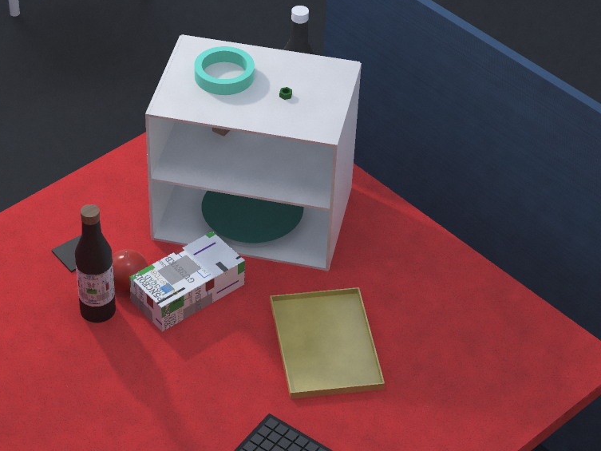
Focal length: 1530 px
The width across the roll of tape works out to 0.3 feet.
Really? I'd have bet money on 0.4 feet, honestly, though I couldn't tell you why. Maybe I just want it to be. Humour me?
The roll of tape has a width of 0.3 feet.
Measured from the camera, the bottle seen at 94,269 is 8.1 feet away.
